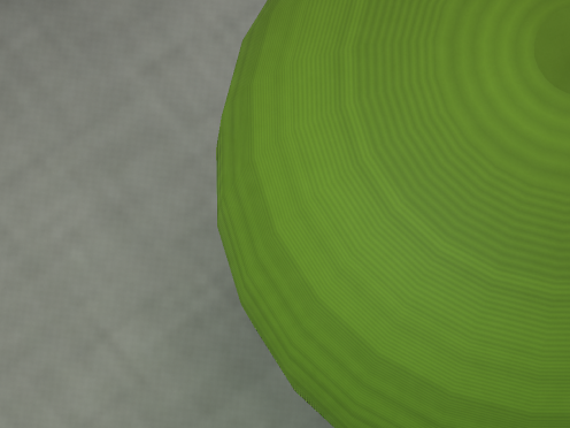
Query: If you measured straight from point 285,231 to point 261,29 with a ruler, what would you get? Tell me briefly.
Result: The segment joining point 285,231 and point 261,29 has a length of 1 inch.
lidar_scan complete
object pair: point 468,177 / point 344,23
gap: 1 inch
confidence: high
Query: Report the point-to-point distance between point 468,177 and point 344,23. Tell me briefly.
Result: Point 468,177 and point 344,23 are 1 inch apart.
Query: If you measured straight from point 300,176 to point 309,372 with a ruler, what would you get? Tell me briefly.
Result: In the real scene, point 300,176 and point 309,372 are separated by 1 inch, point to point.
